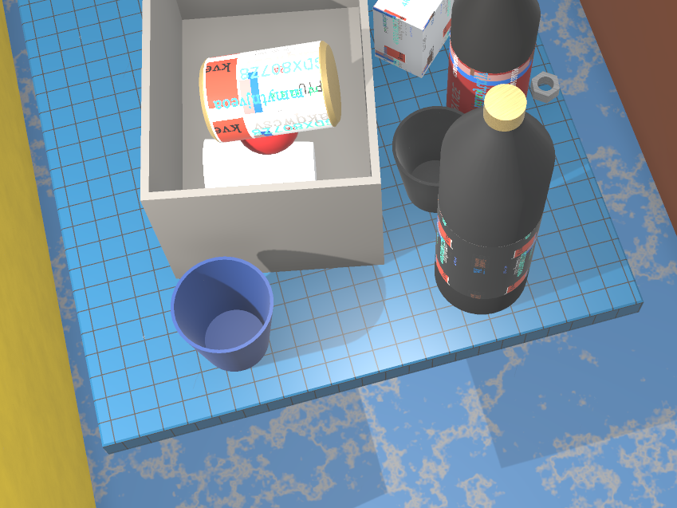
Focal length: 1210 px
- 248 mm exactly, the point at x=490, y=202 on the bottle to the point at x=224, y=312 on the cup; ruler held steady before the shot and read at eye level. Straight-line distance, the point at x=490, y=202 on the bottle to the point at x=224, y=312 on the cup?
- 248 mm
